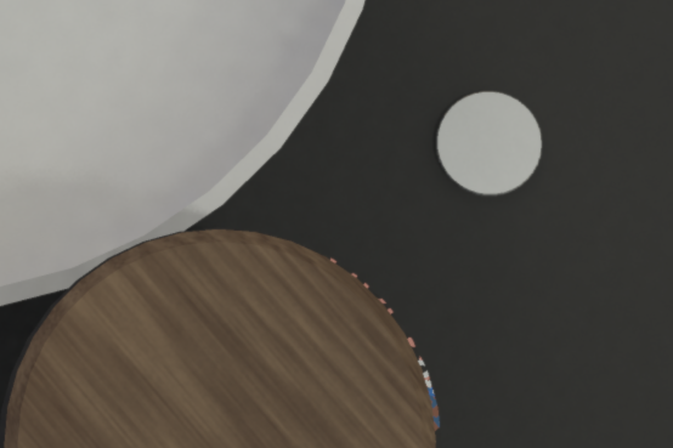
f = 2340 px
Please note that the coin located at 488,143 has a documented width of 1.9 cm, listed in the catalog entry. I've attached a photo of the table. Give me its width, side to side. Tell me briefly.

1.9 cm

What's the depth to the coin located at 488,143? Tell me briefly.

42.7 cm from the camera.

